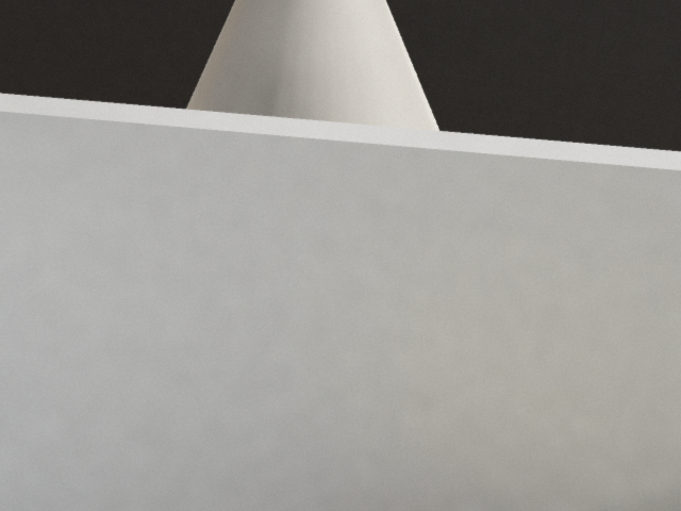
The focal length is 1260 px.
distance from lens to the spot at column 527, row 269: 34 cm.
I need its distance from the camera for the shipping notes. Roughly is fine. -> No need to estimate: it's 34 cm.
